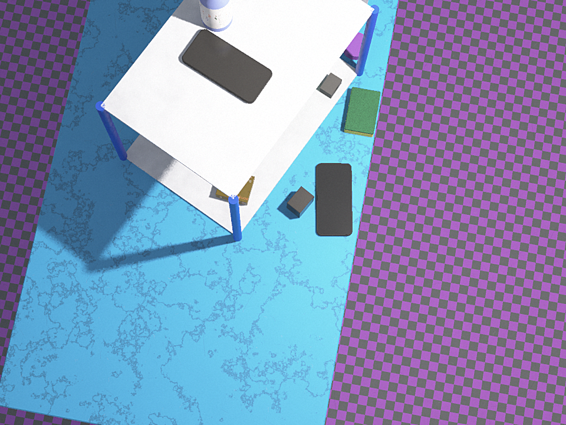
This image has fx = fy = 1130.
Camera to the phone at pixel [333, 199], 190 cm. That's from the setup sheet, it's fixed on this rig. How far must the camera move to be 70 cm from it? That comes to 120 cm.
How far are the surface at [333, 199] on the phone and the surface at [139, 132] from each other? 40 cm
